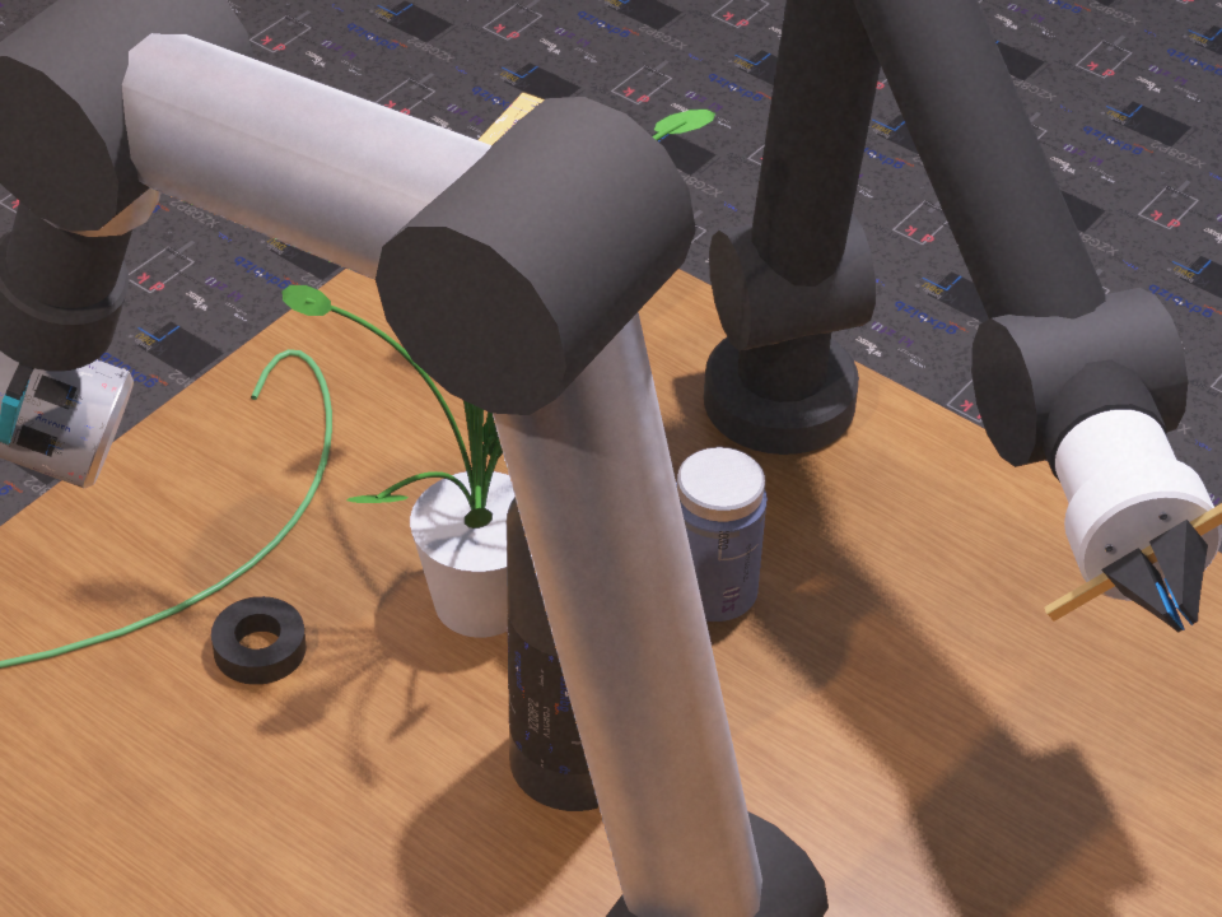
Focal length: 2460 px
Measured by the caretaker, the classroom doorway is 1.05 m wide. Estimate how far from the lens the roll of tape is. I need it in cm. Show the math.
True span ~ 6.3 cm
Edge pixels: (212, 647), (304, 634)
Apparent span = sqrt((304 - 212)**2 + (647 - 634)**2) = 93 px
Distance = focal length * true span / apparent span = 2460 * 6.3 / 93 = 166.6 cm
